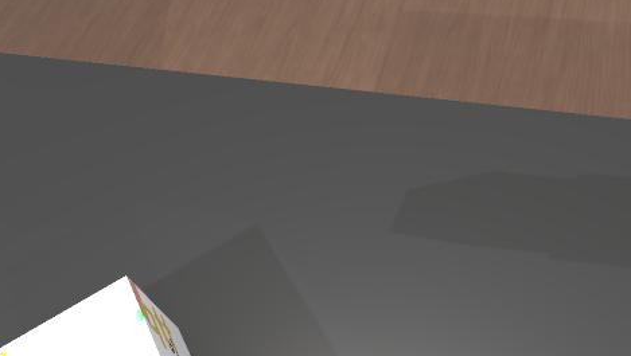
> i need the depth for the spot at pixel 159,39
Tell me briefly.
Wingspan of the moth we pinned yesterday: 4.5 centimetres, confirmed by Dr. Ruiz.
Close to 148.4 centimetres.
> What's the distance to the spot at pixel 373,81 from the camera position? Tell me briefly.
Its depth is about 127.9 centimetres.
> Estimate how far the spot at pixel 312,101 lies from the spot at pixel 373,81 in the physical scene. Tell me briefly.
About 104.9 centimetres apart.
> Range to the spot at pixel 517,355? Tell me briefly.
Depth: 17.9 centimetres.
